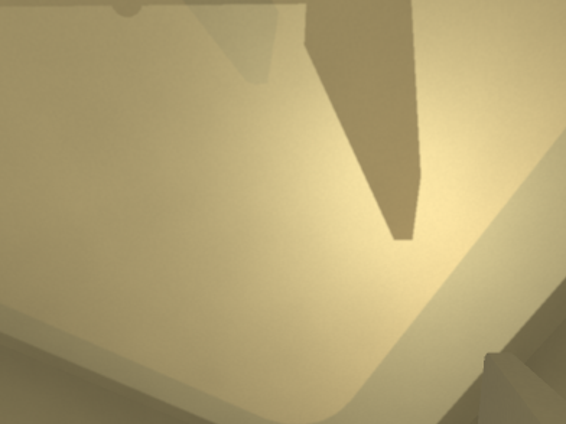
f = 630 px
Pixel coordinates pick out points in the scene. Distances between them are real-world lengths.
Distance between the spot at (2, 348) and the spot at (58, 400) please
approx. 1.9 centimeters

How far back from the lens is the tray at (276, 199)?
approx. 13.5 centimeters

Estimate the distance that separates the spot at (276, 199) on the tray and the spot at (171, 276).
approx. 3.1 centimeters

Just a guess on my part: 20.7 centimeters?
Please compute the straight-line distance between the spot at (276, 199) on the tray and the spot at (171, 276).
approx. 3.1 centimeters

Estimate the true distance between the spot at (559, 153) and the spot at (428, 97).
approx. 3.1 centimeters

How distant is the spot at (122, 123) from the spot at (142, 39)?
approx. 1.8 centimeters

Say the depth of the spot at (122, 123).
approx. 12.8 centimeters

